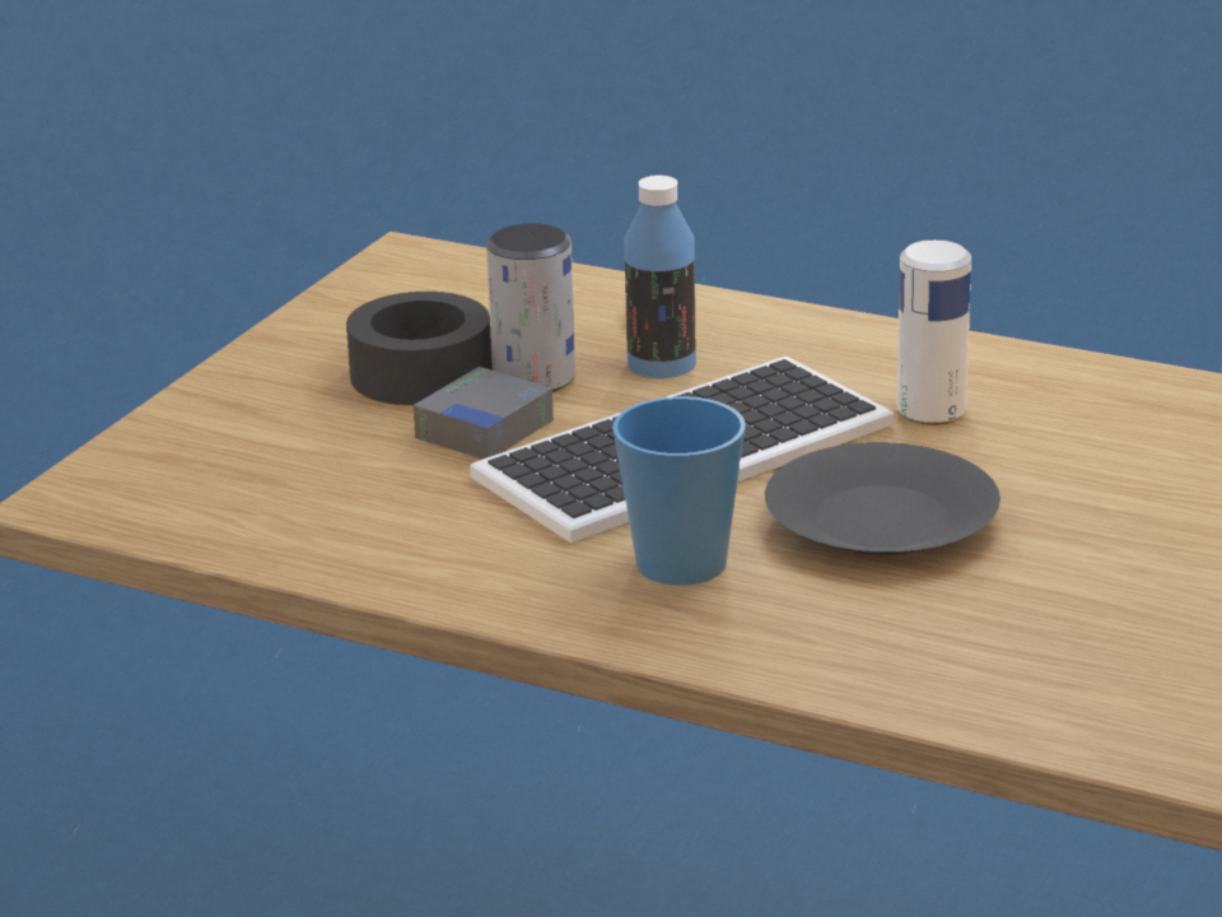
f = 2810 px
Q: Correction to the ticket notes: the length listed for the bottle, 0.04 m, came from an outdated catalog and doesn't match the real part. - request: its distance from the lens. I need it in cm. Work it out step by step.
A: Actual size ≈ 16.2 cm
Edges: (658, 176), (661, 377)
Size in pixels = sqrt((661 - 658)^2 + (377 - 176)^2) = 201 px
Depth = focal length * actual size / size in pixels = 2810 * 16.2 / 201 = 226.5 cm
